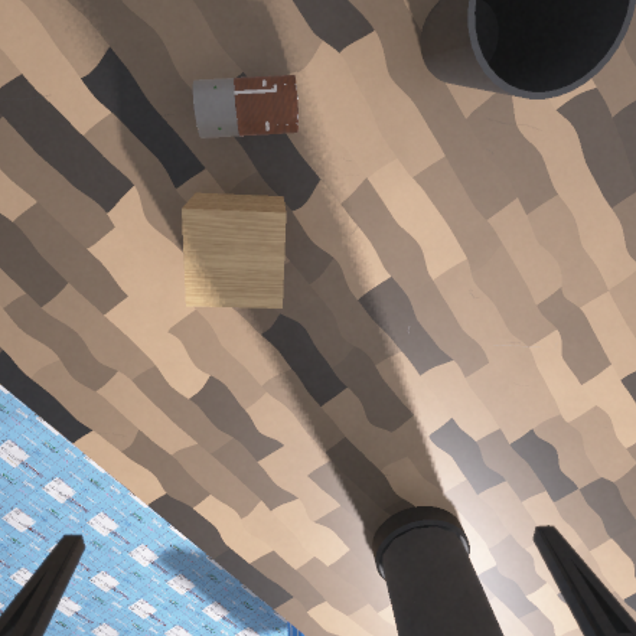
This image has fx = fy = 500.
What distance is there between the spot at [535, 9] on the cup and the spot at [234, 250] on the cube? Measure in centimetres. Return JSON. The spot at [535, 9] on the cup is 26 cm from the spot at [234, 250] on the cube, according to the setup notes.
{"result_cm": 26}
